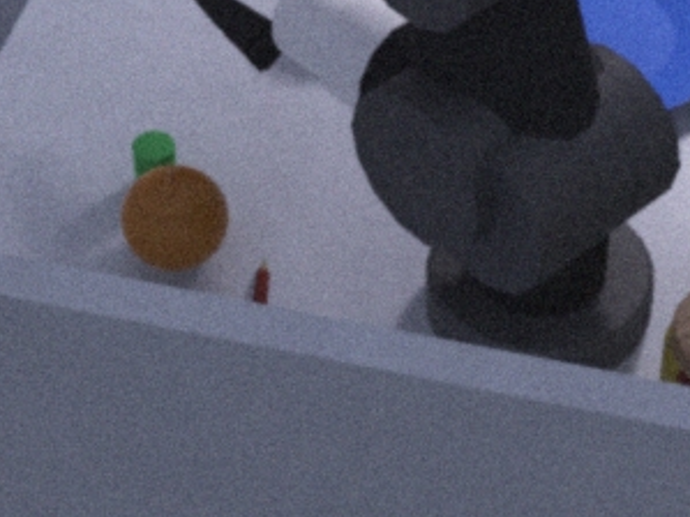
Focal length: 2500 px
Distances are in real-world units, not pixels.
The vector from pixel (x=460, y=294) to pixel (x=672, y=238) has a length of 0.17 m.
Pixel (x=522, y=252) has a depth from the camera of 1.45 m.
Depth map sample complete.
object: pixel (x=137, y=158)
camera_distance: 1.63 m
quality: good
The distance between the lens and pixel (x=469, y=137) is 1.42 m.
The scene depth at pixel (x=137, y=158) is 1.63 m.
